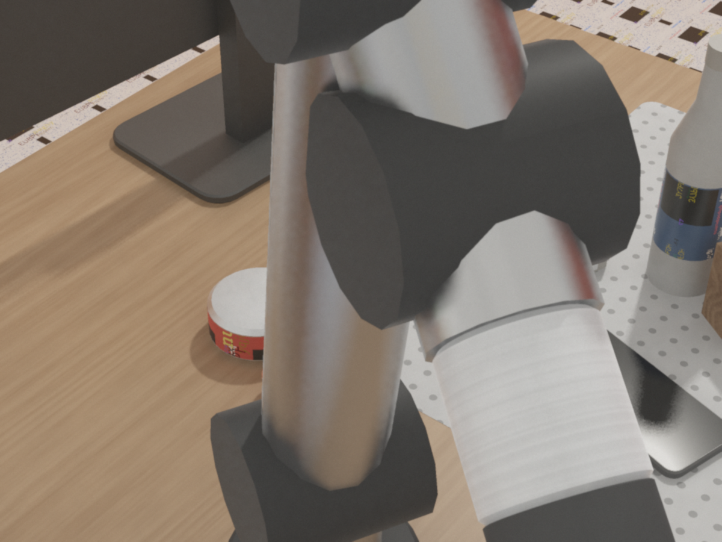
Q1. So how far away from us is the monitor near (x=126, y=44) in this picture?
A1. 1180 mm

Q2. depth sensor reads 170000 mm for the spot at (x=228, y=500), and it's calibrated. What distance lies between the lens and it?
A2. About 857 mm, going by the photo. Is 170000 mm a typo?

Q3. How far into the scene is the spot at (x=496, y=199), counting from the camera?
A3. 532 mm

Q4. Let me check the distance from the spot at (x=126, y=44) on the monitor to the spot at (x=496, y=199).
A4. 718 mm

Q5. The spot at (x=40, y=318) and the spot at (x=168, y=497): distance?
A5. 234 mm

